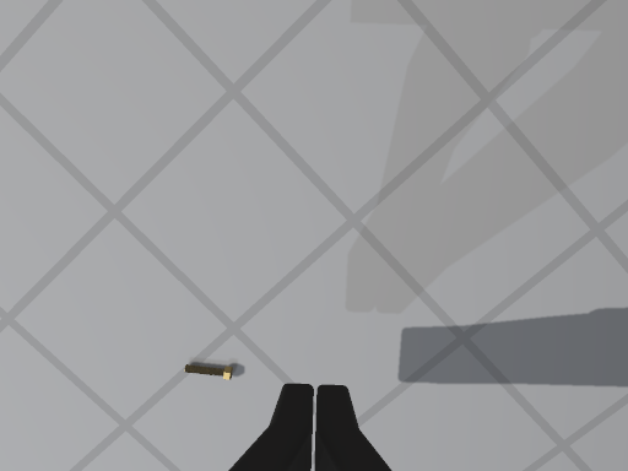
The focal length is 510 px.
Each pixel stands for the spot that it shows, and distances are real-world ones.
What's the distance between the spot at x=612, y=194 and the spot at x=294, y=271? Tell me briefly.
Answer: About 11.2 cm apart.
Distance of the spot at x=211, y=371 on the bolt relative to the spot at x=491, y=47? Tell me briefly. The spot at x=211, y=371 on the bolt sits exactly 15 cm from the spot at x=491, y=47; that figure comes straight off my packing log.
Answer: From what you told me, 15 cm.
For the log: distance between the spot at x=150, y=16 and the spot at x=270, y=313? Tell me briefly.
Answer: I get 11 cm.
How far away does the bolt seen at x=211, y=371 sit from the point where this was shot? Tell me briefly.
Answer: 18.9 cm.
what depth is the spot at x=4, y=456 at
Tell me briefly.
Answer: The camera is 20.4 cm from the spot at x=4, y=456.
